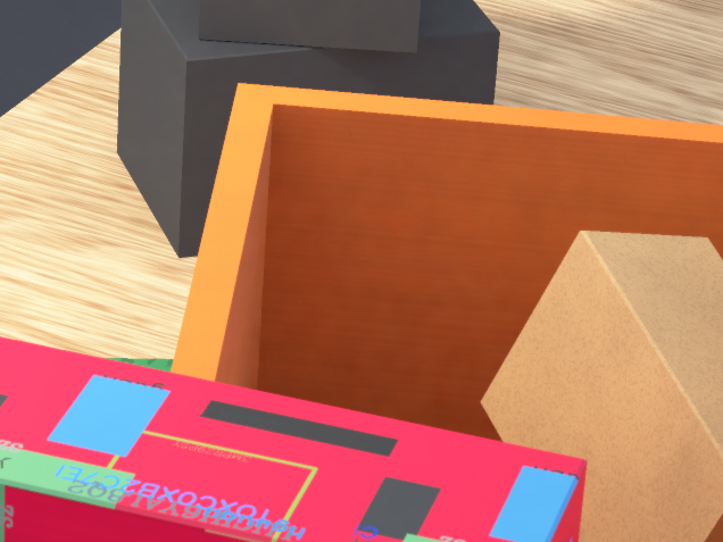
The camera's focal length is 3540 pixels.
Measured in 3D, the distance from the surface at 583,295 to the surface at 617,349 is 0.9 in.
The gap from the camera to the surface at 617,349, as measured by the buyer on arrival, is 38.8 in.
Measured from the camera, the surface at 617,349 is 38.8 in away.
